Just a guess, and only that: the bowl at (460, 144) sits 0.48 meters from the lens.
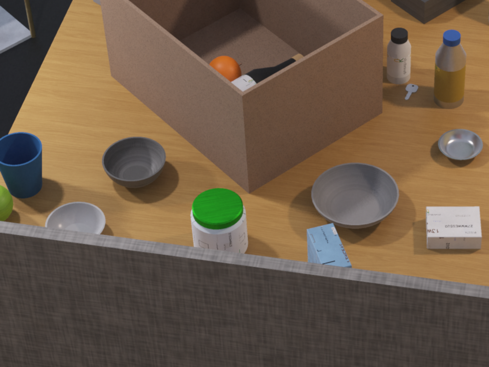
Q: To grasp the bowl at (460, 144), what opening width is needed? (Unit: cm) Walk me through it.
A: Distance ≈ 273.0 cm
Edge pixels: (438, 144), (482, 144)
Size in pixels = 482 − 438 = 44 px
Focal length ≈ 1600 px
Real size = distance × size in pixels ÷ focal length = 273.0 × 44 ÷ 1600 = 7.5 cm
